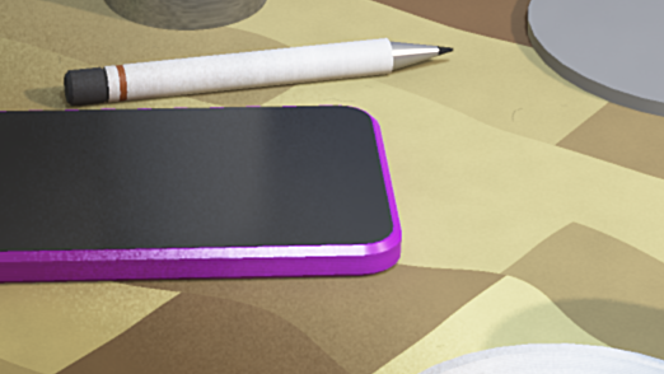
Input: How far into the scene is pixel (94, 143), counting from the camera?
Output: Approximately 674 mm.
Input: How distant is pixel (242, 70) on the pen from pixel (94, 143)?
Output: Approximately 54 mm.
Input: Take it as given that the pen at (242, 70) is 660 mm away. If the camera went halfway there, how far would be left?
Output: 330 mm.
